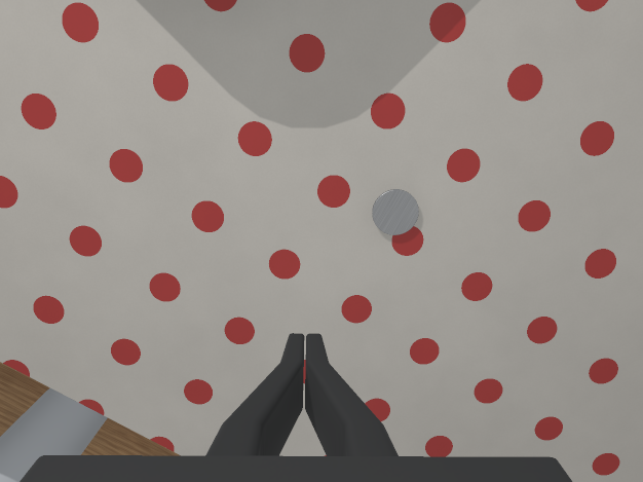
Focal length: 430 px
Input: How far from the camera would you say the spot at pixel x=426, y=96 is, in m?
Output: 0.203 m
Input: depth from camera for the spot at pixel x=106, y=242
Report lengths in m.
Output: 0.221 m
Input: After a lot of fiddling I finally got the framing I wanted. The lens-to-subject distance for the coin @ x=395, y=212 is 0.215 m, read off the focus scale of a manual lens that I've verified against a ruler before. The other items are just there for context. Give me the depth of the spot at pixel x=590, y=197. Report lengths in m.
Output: 0.216 m
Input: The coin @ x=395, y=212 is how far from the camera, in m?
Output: 0.215 m
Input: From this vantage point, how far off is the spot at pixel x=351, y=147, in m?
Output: 0.209 m
